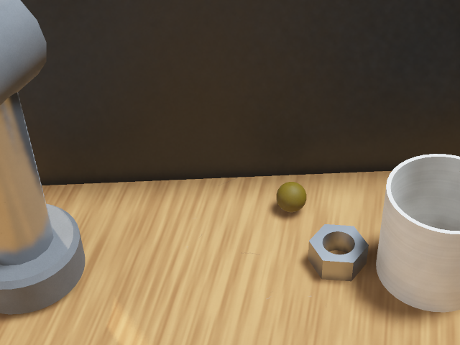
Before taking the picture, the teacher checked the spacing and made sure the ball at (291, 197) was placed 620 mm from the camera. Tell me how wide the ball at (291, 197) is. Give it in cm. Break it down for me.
Distance = 62.0 cm (given)
Edges: (276, 196), (306, 196)
Span in pixels = 306 − 276 = 30 px
Focal length ≈ 760 px
True span = distance × span in pixels / focal length = 62.0 × 30 / 760 = 2.4 cm
